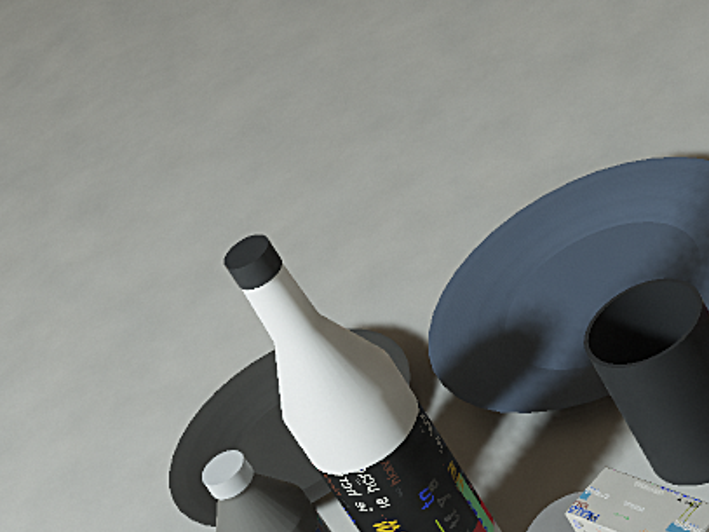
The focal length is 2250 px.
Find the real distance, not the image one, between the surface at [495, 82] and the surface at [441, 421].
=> 0.43 metres.
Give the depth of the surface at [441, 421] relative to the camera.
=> 1.62 metres.
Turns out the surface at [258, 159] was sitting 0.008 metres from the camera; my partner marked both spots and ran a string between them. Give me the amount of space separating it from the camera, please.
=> That 0.008 metres doesn't fit this picture. I'd estimate 2.05 metres.
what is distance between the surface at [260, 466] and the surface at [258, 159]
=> 0.45 metres.
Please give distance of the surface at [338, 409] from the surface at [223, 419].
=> 0.4 metres.
